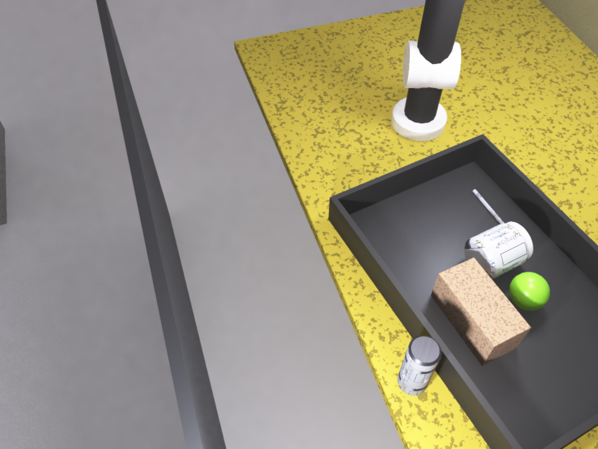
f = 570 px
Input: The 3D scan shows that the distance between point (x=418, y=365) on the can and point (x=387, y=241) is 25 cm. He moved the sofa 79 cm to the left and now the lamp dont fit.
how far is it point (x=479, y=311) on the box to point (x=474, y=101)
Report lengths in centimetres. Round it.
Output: 48 cm
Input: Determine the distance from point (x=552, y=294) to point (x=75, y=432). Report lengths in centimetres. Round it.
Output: 95 cm
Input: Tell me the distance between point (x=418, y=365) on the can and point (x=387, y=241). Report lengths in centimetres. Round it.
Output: 25 cm
